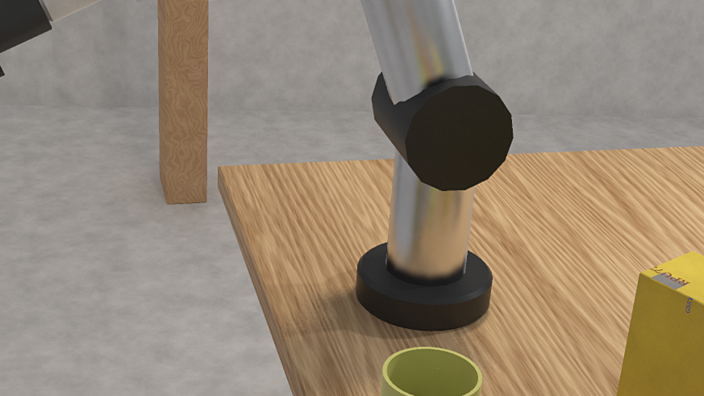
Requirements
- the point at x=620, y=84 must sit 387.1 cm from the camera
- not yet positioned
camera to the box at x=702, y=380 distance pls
84.4 cm
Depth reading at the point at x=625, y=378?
90.1 cm
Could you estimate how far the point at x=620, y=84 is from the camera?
368.9 cm
